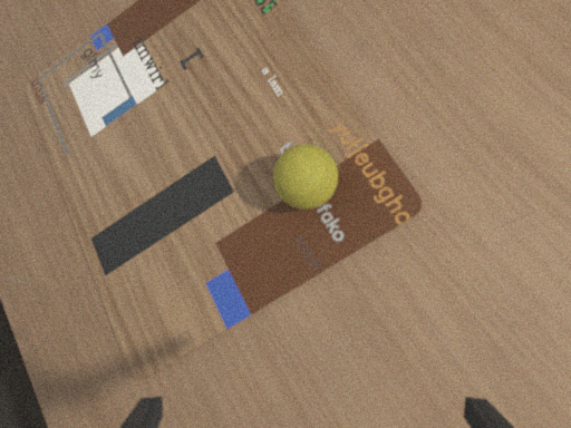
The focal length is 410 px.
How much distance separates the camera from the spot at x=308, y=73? 12.3in
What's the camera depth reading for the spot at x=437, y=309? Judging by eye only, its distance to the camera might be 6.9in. 10.1in
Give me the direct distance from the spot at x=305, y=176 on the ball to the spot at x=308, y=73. 4.1in
